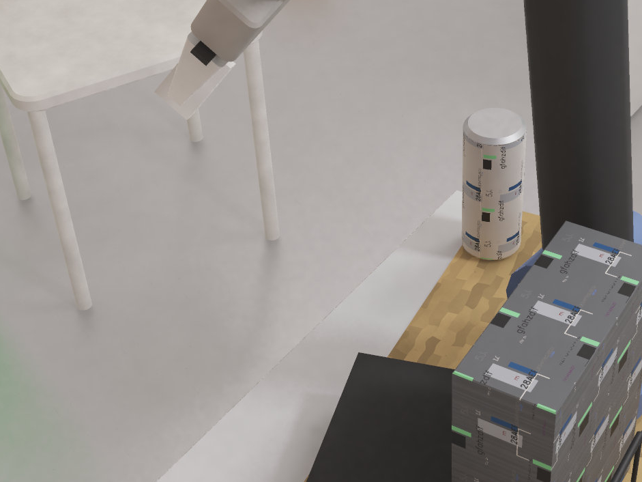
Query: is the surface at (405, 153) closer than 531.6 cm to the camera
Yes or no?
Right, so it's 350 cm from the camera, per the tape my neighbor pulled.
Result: Yes.
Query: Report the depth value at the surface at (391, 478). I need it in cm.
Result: About 119.3 cm.
